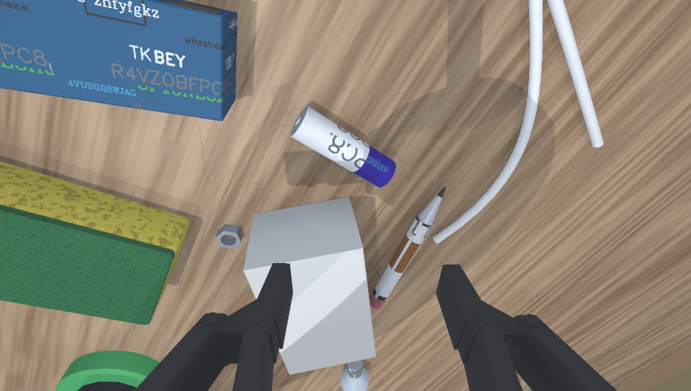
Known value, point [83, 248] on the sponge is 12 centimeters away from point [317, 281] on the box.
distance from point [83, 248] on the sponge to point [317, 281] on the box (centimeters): 12
